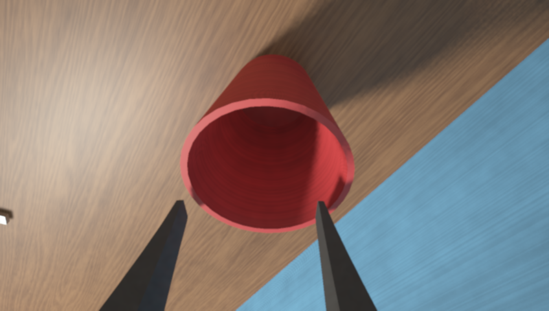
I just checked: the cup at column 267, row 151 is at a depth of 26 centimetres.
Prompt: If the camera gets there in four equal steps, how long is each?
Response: Going by the figure you gave, it's 6.5 centimetres.

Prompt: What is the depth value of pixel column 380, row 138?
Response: 29.6 centimetres.

